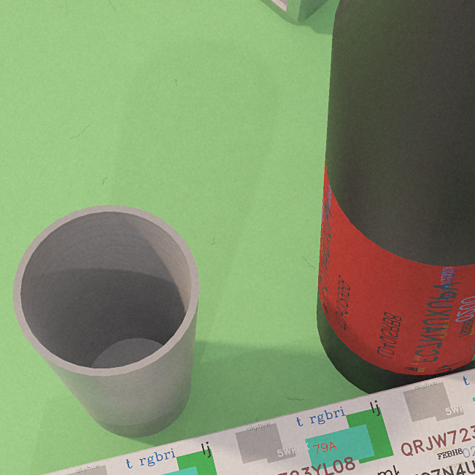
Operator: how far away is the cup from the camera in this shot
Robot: approximately 60.8 cm
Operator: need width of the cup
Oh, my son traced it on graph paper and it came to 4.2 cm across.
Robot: 4.2 cm
